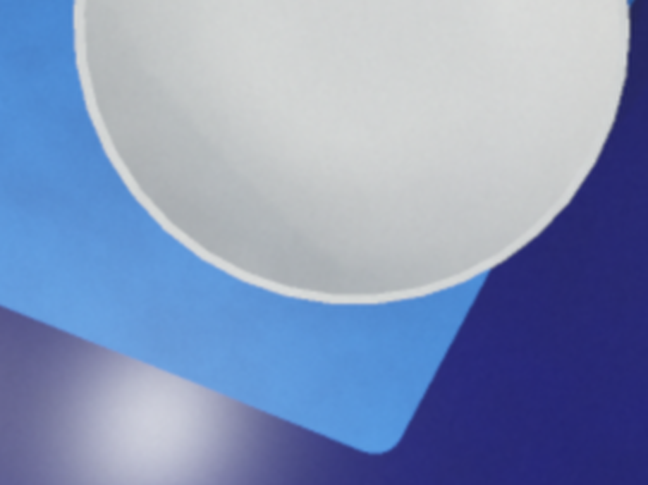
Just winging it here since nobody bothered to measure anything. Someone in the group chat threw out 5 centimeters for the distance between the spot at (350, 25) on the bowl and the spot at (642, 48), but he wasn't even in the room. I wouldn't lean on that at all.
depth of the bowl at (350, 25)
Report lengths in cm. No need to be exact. about 32 centimeters
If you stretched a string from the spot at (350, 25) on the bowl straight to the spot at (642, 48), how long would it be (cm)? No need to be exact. about 11 centimeters
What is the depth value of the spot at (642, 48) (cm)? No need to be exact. about 33 centimeters
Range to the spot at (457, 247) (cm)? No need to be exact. about 32 centimeters
